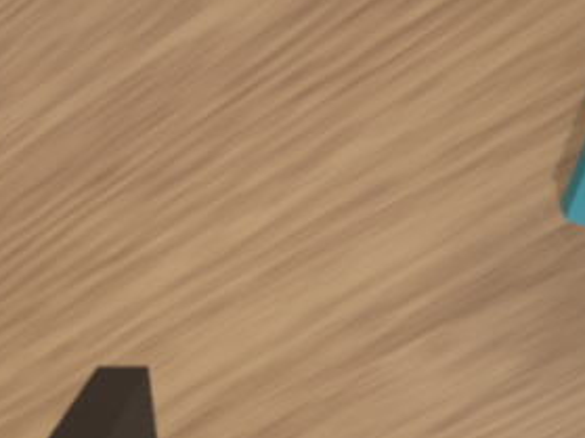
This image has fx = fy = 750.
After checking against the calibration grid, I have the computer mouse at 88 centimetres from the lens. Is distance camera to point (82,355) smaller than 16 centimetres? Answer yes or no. no
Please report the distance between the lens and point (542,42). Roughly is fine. About 18 centimetres.
